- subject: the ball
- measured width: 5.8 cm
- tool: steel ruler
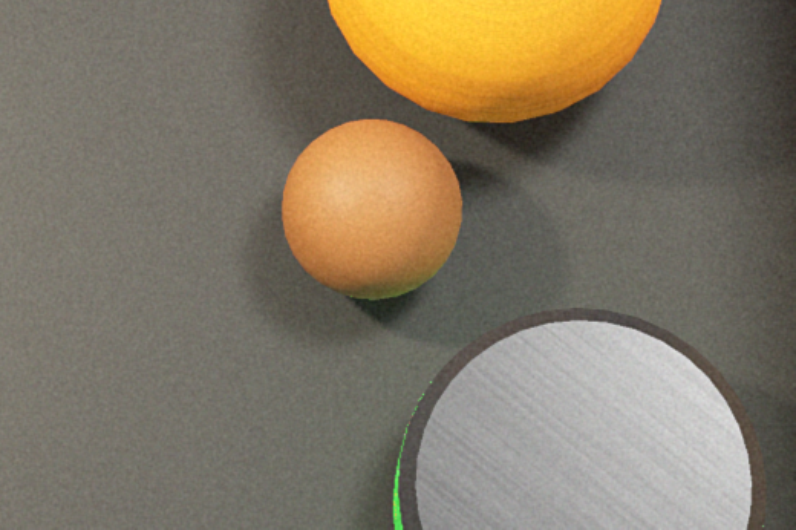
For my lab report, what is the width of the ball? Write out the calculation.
Real size = 5.8 cm, as given
So the width is 5.8 cm.
